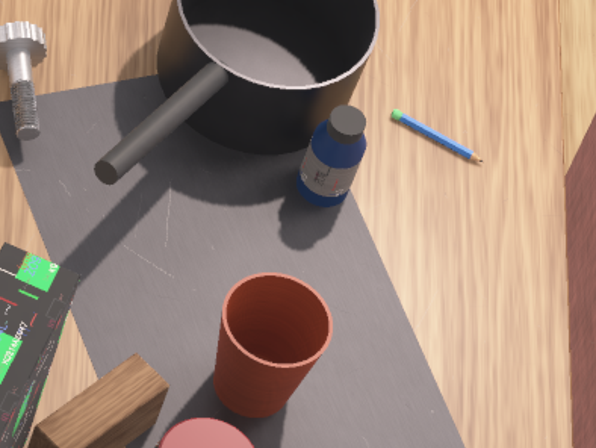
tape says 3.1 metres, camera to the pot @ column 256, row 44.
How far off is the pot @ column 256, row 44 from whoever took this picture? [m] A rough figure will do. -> 3.1 metres
